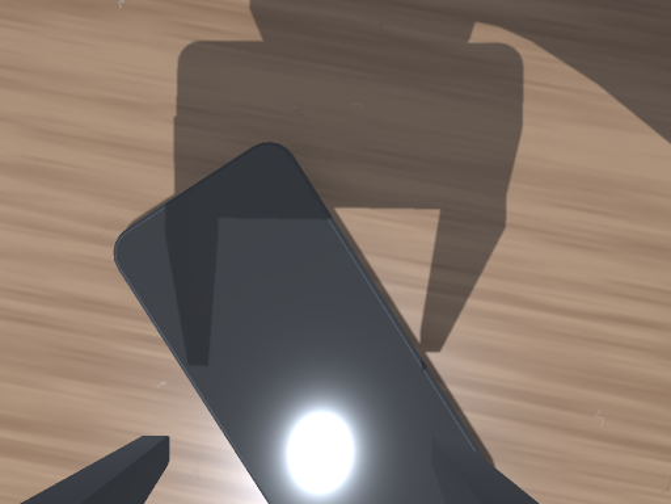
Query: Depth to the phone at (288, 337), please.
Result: 15 cm
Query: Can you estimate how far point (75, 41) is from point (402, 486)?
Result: 21 cm
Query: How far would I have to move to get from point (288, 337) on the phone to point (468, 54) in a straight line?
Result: 12 cm
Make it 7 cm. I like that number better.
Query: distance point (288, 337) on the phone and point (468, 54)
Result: 12 cm
